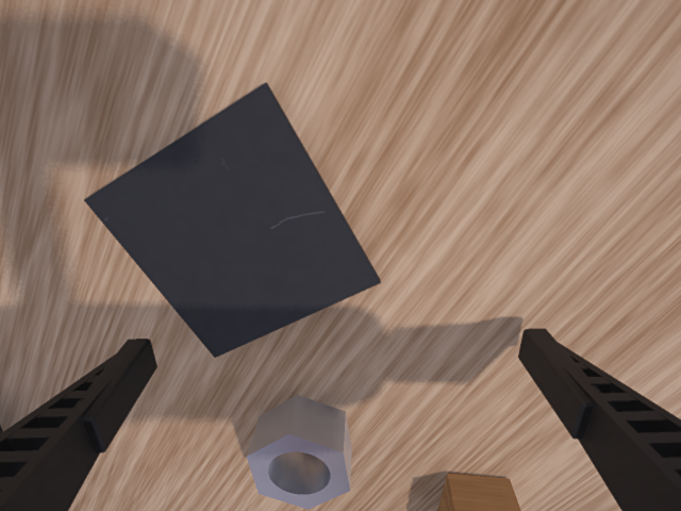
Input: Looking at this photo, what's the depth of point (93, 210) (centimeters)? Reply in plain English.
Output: The camera is 11 cm from point (93, 210).
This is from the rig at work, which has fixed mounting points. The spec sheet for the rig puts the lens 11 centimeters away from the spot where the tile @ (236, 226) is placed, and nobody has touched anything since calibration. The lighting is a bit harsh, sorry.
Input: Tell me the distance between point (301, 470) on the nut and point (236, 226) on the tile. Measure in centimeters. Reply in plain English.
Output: I get 9.4 cm.
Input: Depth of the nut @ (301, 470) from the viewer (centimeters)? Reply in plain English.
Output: That's 14.3 cm.
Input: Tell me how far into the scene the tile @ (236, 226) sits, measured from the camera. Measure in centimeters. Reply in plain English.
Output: I'll go with the given 11 cm.
